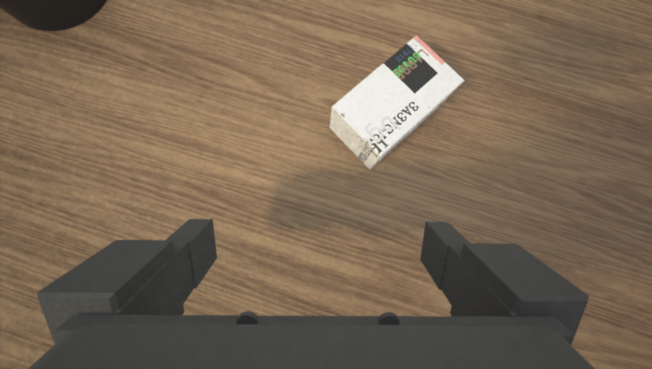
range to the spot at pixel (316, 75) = 7.5 inches
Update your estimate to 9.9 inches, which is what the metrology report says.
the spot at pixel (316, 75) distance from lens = 9.9 inches
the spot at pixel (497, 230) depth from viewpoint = 9.1 inches
